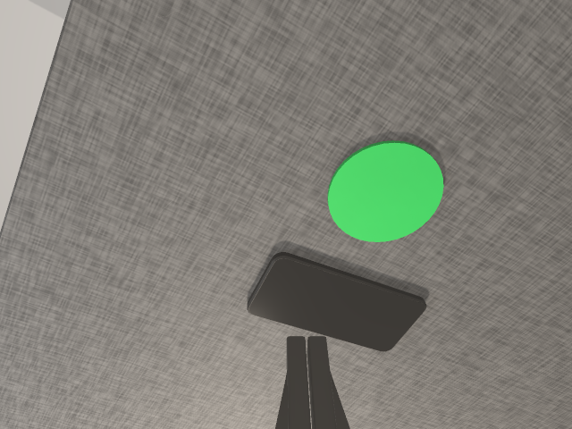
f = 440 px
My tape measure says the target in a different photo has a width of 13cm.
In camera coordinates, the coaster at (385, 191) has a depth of 35cm.
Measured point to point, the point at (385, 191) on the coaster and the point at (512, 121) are 10cm apart.
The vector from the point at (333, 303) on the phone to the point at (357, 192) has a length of 12cm.
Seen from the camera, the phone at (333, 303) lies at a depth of 41cm.
